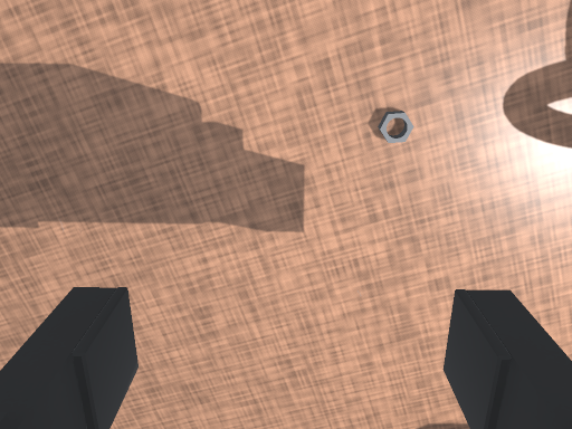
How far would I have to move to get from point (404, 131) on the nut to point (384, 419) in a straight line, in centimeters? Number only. 12.7
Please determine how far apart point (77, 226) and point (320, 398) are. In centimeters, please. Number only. 12.2
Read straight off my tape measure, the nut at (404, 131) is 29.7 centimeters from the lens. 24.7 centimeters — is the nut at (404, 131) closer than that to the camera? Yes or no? no
